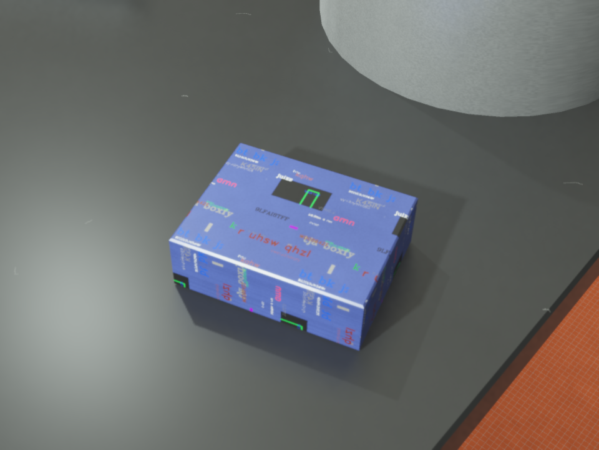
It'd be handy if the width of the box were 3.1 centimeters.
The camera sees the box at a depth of 36.9 centimeters.
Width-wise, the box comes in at 9 centimeters.
